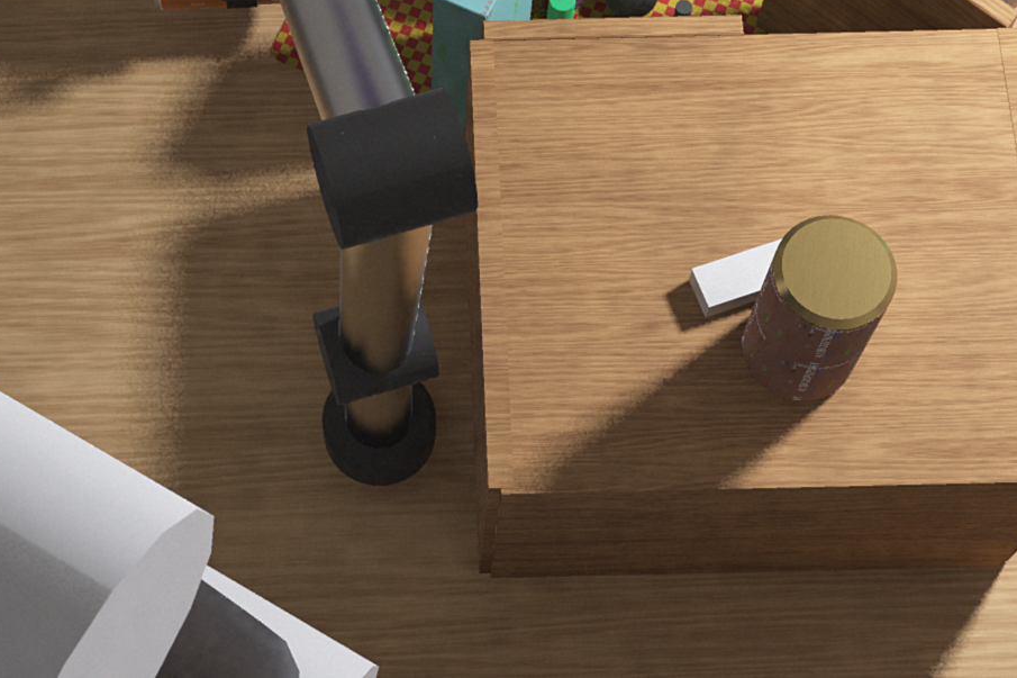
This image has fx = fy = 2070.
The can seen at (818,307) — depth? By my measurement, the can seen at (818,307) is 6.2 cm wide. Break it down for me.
Physical size = 6.2 cm (given)
Endpoints: (762, 286), (873, 330)
Apparent size = sqrt((873 - 762)^2 + (330 - 286)^2) = 119 px
Depth = focal length * physical size / apparent size = 2070 * 6.2 / 119 = 107.8 cm
